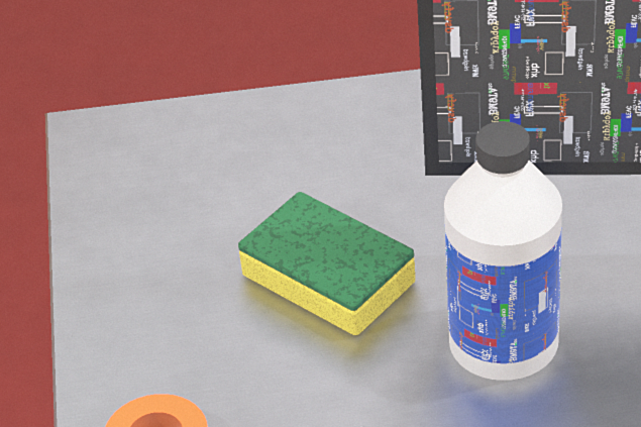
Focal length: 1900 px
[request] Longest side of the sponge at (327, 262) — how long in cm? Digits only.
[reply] 10.1
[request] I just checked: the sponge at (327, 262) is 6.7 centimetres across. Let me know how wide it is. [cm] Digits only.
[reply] 6.7
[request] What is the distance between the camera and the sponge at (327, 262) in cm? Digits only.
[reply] 117.9
